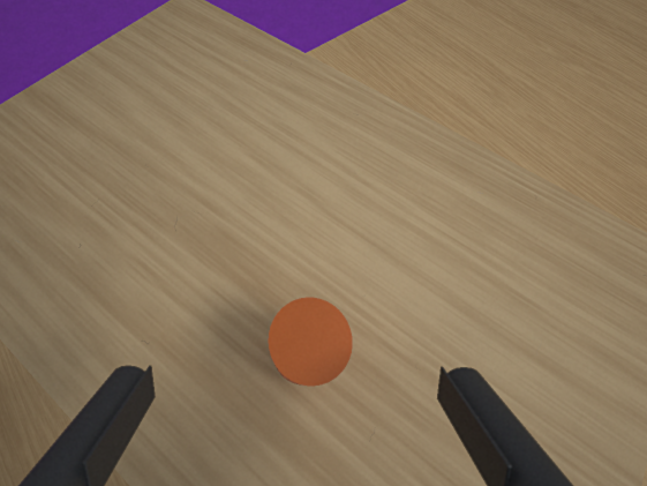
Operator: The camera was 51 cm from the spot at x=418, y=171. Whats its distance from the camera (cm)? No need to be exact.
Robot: 51 cm
